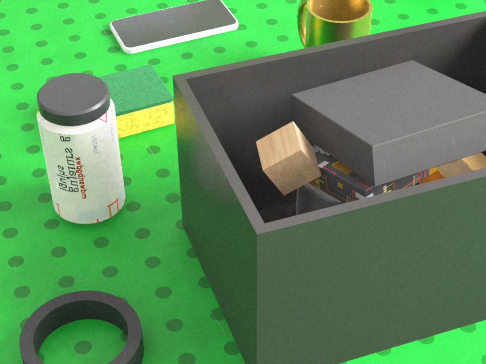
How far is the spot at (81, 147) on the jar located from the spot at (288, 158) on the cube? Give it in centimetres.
About 20cm apart.

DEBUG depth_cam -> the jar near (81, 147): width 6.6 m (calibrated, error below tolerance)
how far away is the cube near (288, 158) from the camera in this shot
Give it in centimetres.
The depth is 74.4cm.

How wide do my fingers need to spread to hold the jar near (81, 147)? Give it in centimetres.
I think there's been a mix-up: it looks like 6.6cm, not 6.6 m.

